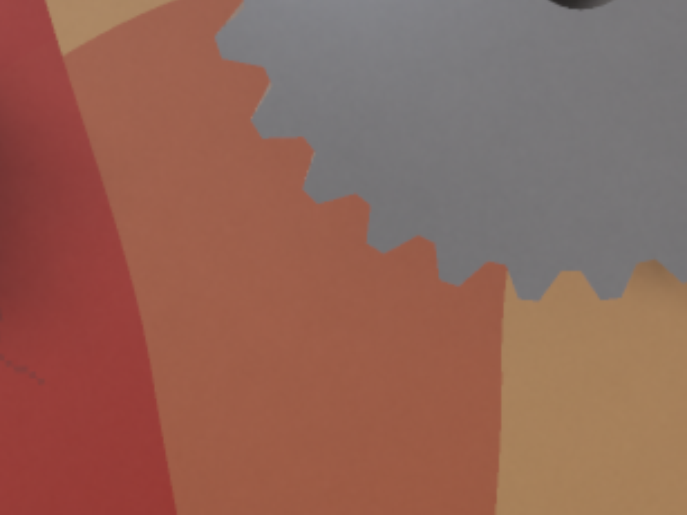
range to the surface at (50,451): 110 mm.
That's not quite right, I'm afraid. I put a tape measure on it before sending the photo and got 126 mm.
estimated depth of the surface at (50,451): 126 mm.
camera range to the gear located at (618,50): 90 mm.
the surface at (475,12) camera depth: 89 mm.
